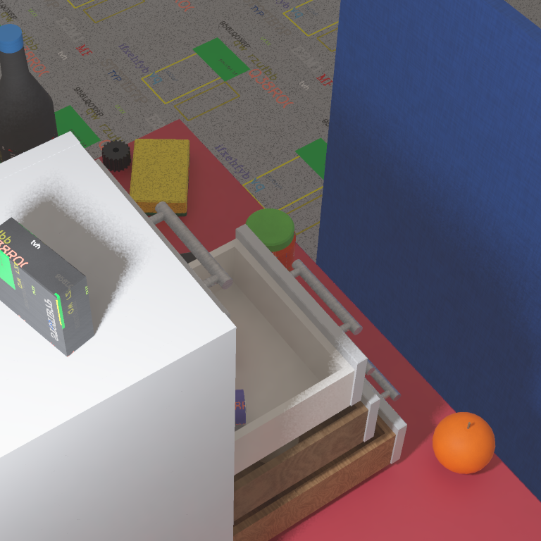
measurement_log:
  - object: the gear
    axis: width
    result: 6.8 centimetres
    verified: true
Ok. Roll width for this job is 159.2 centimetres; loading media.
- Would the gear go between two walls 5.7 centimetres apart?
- no
